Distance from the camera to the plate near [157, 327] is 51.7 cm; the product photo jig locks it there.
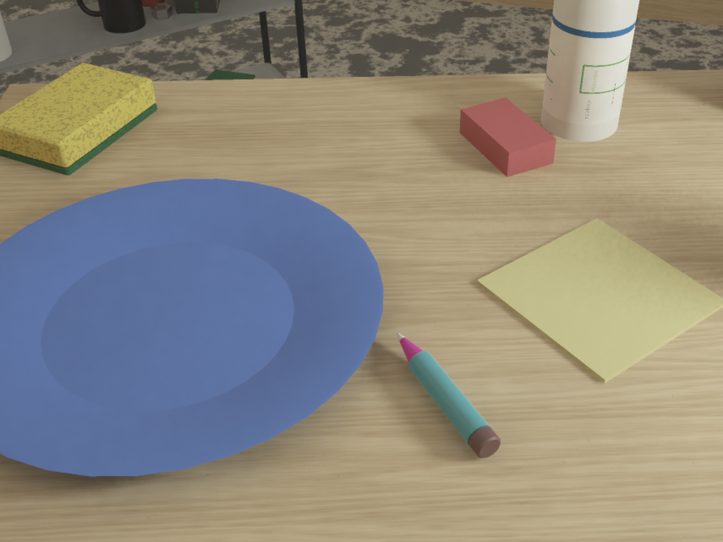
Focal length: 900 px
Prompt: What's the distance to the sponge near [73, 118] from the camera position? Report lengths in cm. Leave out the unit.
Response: 65.7

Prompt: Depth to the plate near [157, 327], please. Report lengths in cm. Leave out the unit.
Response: 51.7

